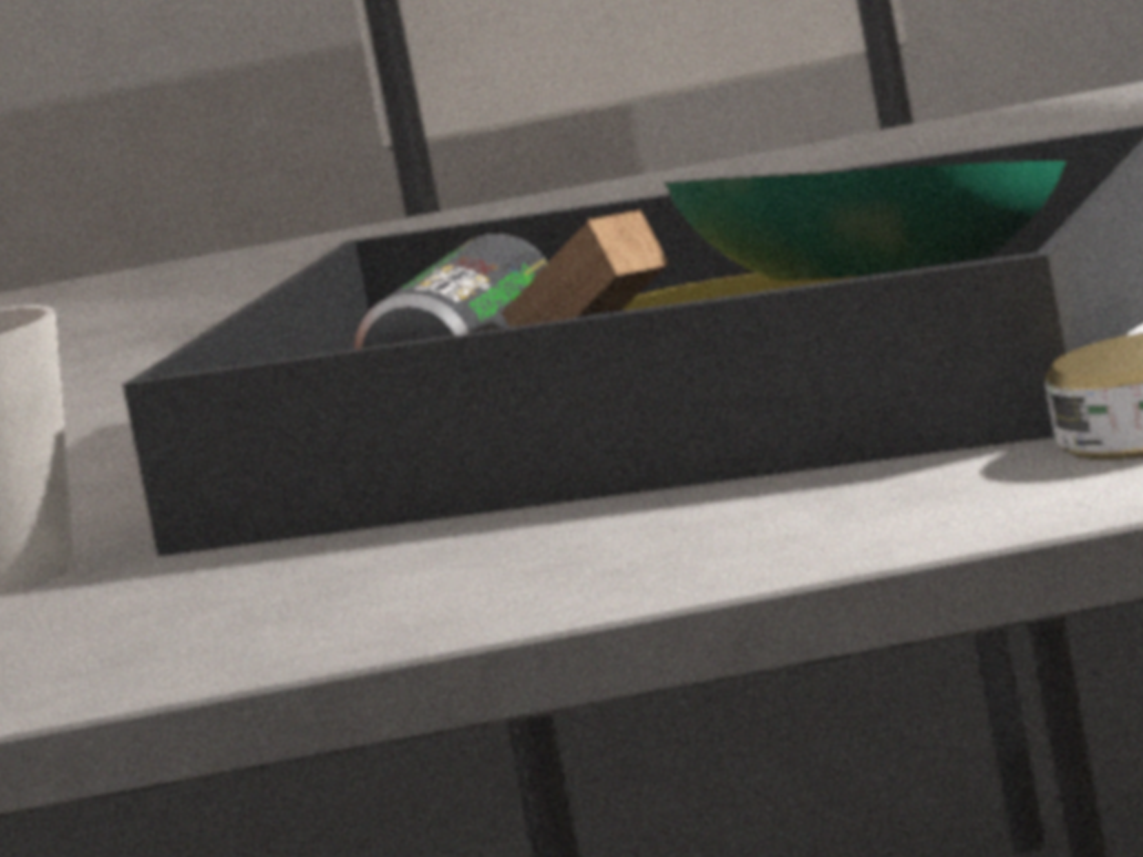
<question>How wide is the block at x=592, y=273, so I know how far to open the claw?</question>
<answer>0.03 m</answer>
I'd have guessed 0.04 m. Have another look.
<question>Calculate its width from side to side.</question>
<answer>0.03 m</answer>
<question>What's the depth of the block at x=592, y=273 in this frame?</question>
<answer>2.27 m</answer>
